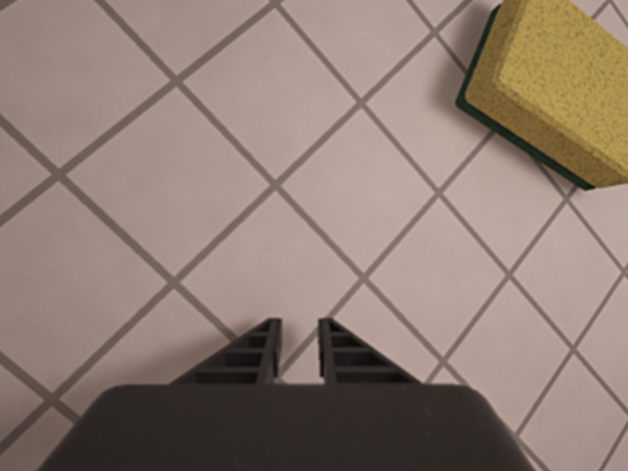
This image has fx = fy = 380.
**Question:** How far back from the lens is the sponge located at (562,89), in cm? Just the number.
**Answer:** 17

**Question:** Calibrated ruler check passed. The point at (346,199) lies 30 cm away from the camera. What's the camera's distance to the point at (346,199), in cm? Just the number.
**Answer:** 30

